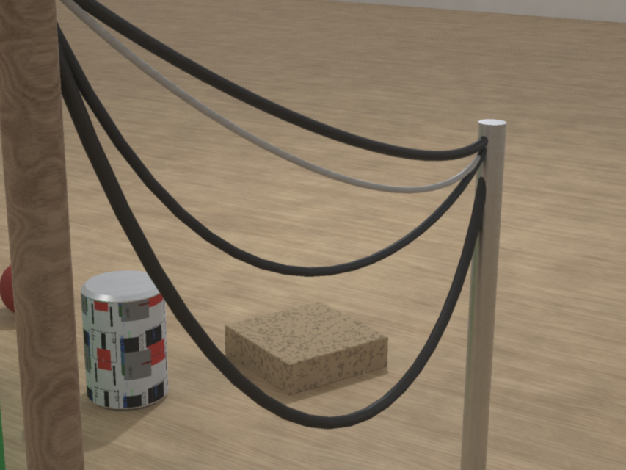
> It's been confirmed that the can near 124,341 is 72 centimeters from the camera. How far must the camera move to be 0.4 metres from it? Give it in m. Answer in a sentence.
Going by the figure you gave, it's 0.32 metres.
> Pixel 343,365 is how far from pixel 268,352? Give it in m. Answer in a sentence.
Measured in 3D, the distance from pixel 268,352 to pixel 343,365 is 0.054 metres.
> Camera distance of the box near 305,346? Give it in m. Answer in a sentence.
The scene depth at the box near 305,346 is 0.781 metres.
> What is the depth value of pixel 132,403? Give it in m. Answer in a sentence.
Pixel 132,403 sits 0.734 metres from the camera.
